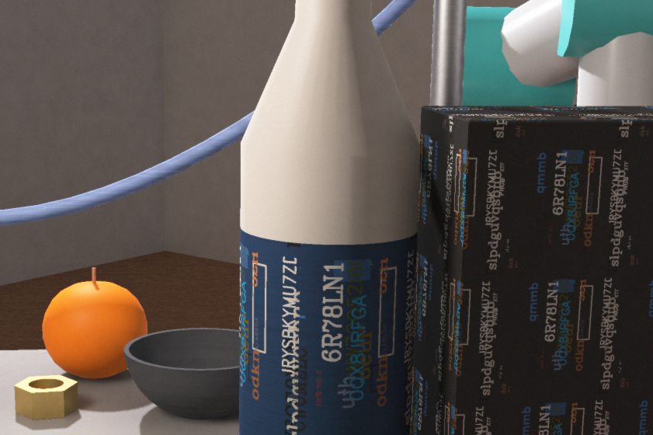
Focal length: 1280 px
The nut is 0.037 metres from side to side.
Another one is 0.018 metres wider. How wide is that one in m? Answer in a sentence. Going by the figure you gave, it's 0.055 metres.
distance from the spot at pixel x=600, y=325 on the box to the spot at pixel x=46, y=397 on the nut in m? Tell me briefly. 0.358 metres
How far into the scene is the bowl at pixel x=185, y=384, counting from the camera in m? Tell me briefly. Depth: 0.735 metres.
